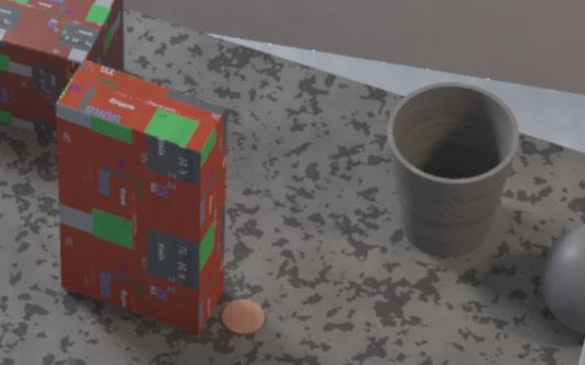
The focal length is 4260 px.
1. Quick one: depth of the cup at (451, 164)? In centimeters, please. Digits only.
259
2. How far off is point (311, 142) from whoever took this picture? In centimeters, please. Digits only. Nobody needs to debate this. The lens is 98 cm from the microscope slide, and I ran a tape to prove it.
262
